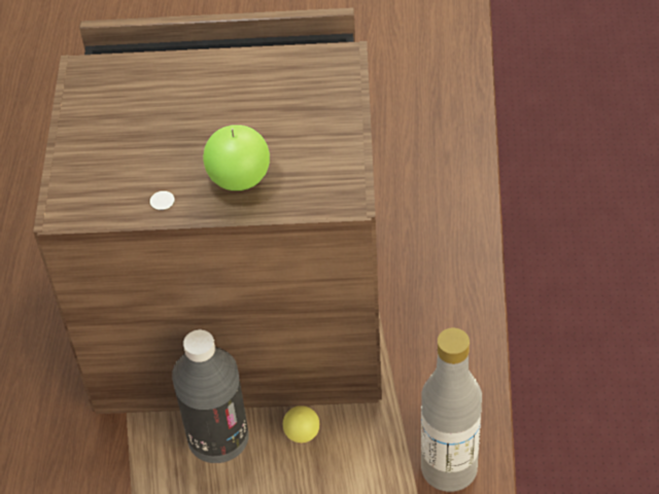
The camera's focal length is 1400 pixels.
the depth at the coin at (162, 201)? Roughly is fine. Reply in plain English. Roughly 1.3 m.
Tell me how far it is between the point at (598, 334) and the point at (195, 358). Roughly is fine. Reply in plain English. It comes to 1.2 m.
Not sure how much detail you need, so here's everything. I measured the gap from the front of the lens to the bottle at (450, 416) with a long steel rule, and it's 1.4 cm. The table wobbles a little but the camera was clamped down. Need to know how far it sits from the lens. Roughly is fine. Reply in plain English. Roughly 1.4 m. The 1.4 cm figure must have the wrong number or unit.
